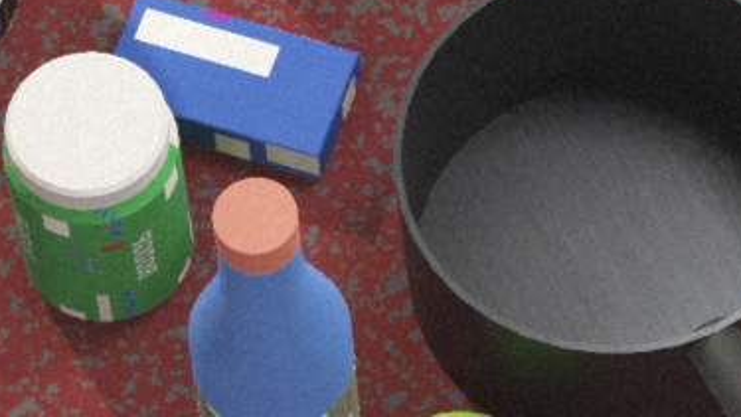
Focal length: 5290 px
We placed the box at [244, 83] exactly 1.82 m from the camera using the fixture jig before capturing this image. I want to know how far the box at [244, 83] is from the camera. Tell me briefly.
It's 1.82 m away.

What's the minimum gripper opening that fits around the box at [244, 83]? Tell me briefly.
0.05 m

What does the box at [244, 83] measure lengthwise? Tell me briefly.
0.08 m end to end.

